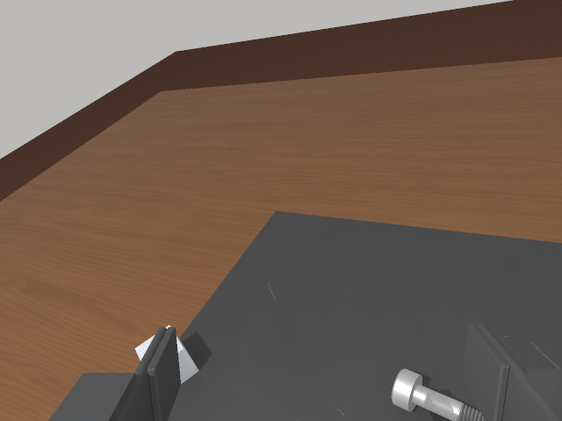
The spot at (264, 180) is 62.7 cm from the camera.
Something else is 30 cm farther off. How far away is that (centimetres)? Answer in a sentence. That would be 92.7 cm.
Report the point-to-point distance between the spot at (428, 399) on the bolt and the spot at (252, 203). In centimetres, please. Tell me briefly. 35.9 cm
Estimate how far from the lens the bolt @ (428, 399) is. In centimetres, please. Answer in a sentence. It's 29 cm away.
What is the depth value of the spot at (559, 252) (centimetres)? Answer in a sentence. That's 38.1 cm.
